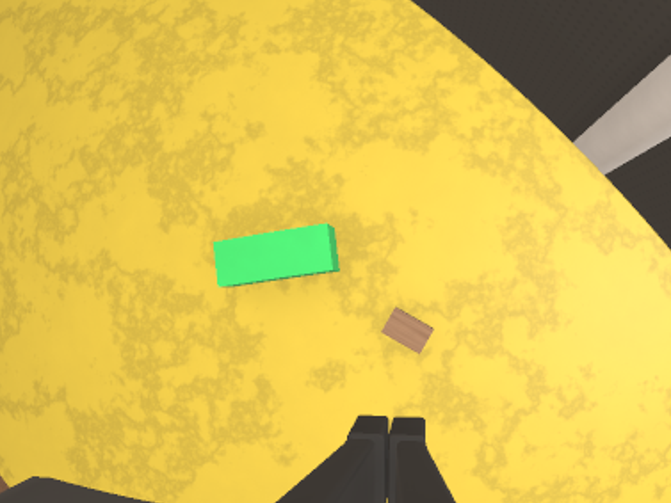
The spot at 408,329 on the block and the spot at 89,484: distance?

431 mm.

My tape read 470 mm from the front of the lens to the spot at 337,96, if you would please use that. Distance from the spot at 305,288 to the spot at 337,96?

192 mm.

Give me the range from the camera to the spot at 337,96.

470 mm.

